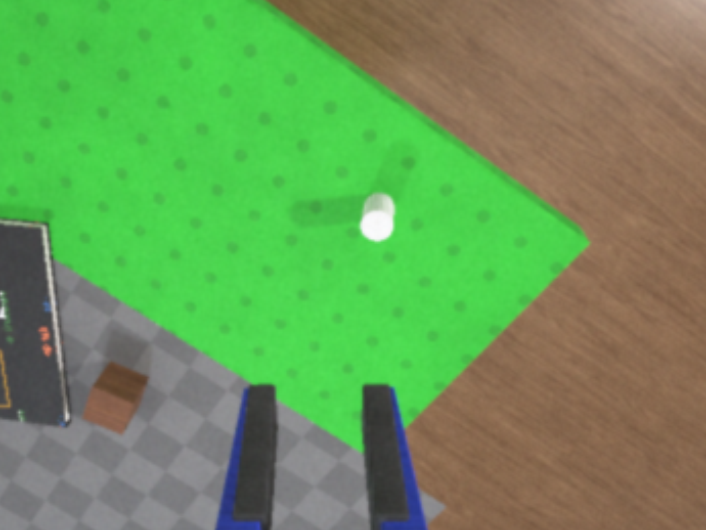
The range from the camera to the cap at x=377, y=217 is 14.6 inches.
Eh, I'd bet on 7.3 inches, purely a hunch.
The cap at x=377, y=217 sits 14.6 inches from the camera.
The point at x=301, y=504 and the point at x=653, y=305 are 43.1 inches apart.
